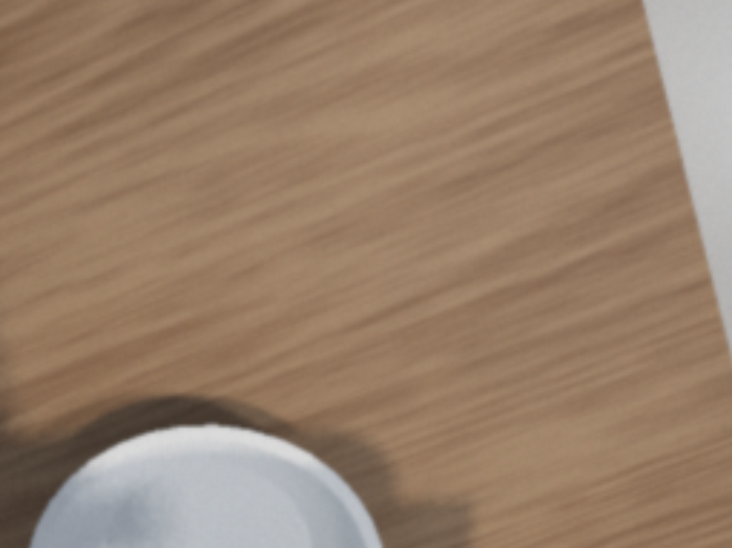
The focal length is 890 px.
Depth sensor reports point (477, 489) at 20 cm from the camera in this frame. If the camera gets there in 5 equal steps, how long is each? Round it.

4 cm

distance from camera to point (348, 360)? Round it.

19 cm

